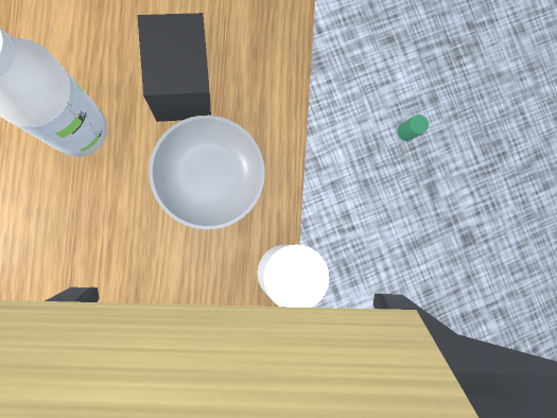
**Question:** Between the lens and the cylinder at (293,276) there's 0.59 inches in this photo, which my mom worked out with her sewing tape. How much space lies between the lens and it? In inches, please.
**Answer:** It looks closer to 12.5 inches, so I'd double-check that 0.59 inches.

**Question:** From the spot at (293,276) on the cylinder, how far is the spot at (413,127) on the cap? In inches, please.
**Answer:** Estimated: 6.9 inches.

